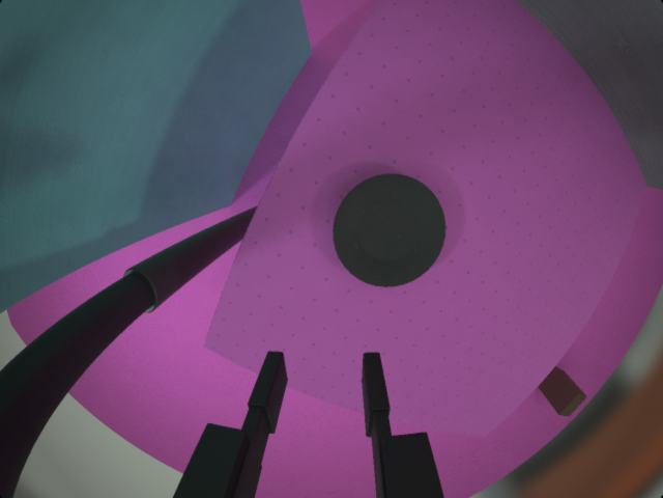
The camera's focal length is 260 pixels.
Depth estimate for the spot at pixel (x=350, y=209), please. About 0.327 m.
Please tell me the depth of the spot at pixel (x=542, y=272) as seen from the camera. About 0.362 m.
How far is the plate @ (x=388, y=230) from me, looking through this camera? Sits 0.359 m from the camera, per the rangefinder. 0.359 m.
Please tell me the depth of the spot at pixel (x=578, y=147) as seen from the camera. About 0.305 m.
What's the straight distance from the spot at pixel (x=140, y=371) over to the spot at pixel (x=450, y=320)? About 2.583 m.
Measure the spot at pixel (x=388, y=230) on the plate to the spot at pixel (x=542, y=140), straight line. About 0.329 m.
